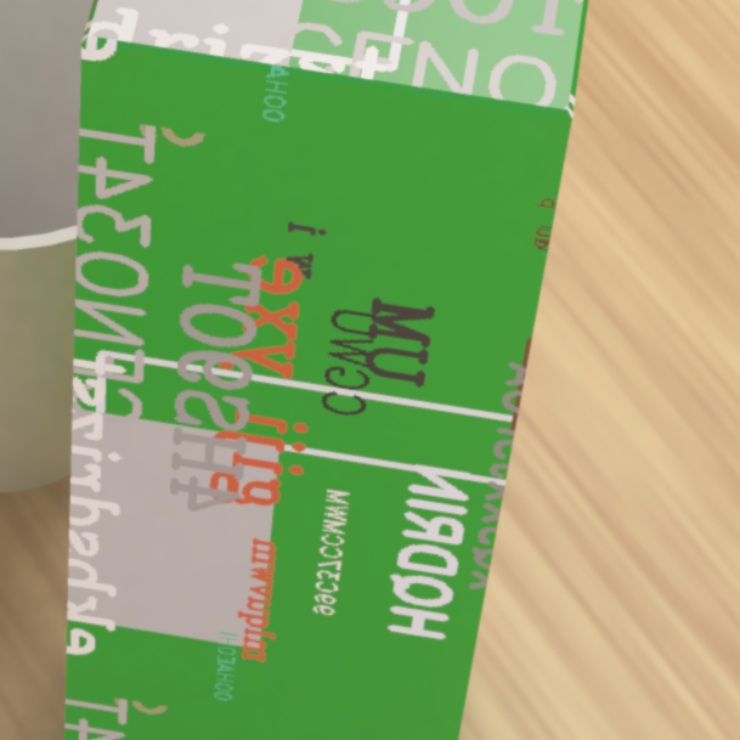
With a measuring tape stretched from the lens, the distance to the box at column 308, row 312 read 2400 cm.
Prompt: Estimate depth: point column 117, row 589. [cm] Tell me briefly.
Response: I'd estimate 55.1 cm.

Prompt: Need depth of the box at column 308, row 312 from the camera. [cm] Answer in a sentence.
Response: About 49.3 cm, going by the photo. Is 2400 cm a typo?

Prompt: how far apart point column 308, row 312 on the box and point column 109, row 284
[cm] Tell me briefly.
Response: My estimate is 3 cm.

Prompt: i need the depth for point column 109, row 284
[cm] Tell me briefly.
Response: Around 49.4 cm.

